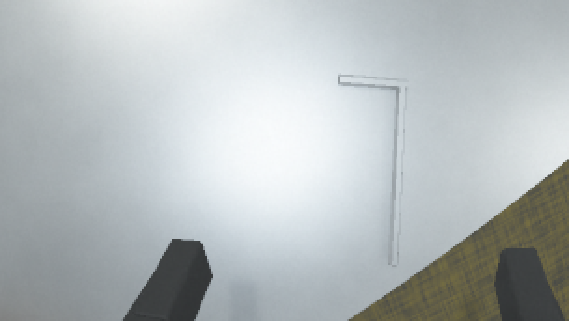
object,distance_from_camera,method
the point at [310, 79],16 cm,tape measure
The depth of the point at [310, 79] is 16 cm.
